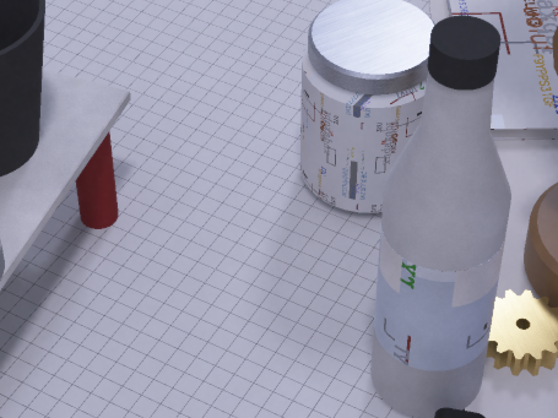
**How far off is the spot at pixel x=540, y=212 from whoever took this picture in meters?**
I'd say 0.82 m.

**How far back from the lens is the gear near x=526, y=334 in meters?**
0.785 m.

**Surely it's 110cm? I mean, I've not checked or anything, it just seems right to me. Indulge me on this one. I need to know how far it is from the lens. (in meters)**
Around 0.785 m.

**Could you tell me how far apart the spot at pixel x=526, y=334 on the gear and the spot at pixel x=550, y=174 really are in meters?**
roughly 0.142 m

